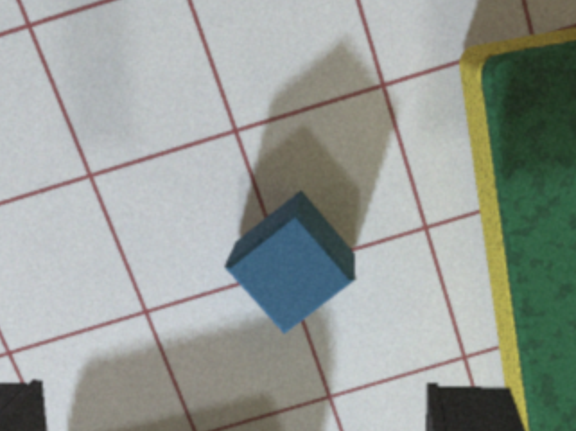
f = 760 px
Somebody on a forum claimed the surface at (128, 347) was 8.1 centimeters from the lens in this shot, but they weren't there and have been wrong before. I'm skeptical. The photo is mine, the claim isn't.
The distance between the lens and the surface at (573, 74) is 12.1 centimeters.
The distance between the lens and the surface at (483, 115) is 13.2 centimeters.
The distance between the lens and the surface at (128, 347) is 17.6 centimeters.
